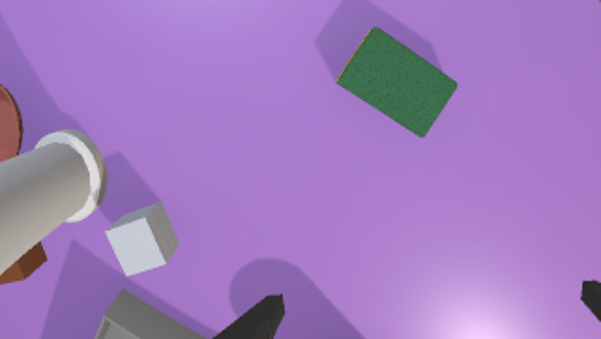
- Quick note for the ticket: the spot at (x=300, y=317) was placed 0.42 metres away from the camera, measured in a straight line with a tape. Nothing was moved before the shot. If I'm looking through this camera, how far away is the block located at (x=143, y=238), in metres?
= 0.356
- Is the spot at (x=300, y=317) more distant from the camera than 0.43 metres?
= No.
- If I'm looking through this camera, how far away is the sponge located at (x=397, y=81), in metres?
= 0.335
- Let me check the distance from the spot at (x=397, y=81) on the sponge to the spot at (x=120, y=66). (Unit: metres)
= 0.249
